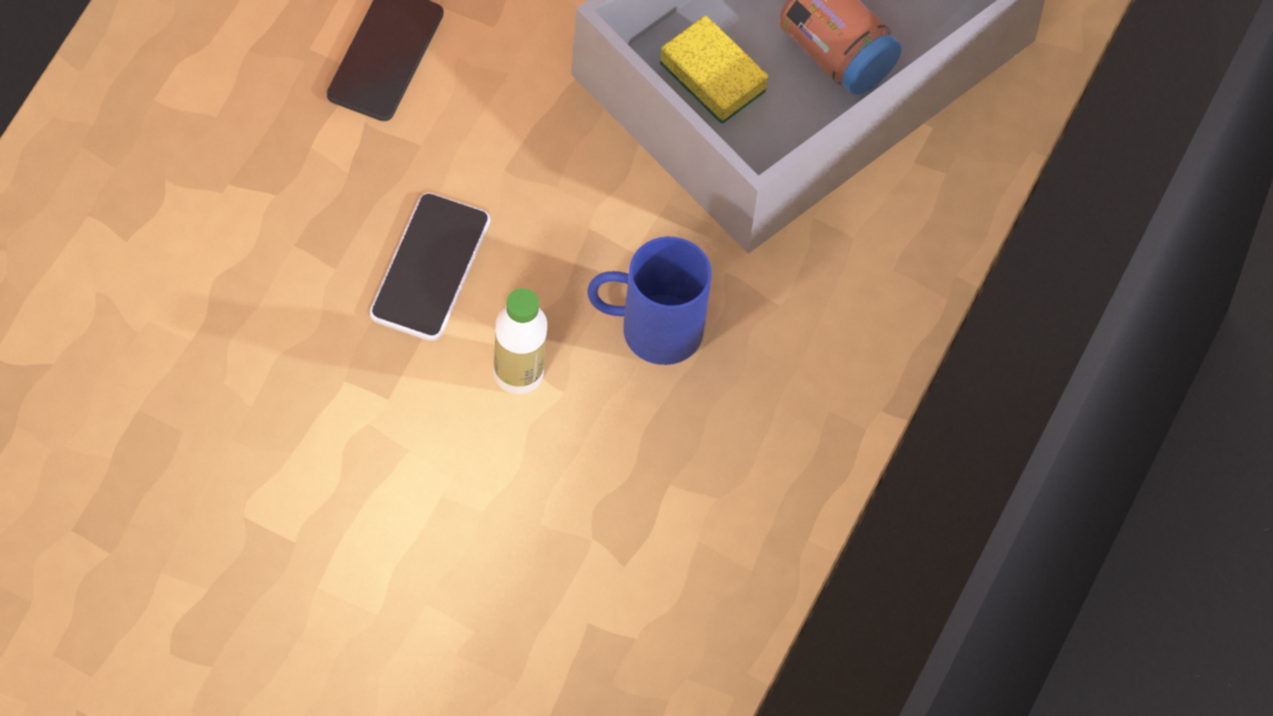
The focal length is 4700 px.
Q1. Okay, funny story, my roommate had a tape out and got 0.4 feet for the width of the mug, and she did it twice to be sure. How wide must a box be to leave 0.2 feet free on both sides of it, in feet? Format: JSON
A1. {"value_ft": 0.8}

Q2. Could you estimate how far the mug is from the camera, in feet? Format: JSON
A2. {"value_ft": 16.6}

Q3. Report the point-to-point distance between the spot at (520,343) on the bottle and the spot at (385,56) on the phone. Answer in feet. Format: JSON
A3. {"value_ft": 1.5}

